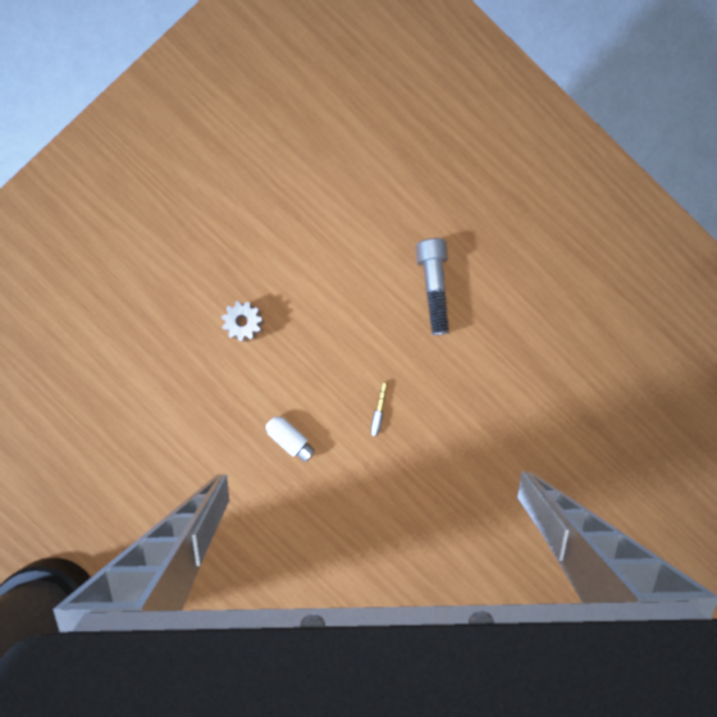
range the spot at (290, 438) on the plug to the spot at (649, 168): 172.3 centimetres
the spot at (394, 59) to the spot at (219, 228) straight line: 25.7 centimetres
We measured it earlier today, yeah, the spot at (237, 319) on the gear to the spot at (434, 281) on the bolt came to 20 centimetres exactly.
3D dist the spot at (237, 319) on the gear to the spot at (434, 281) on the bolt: 20 centimetres
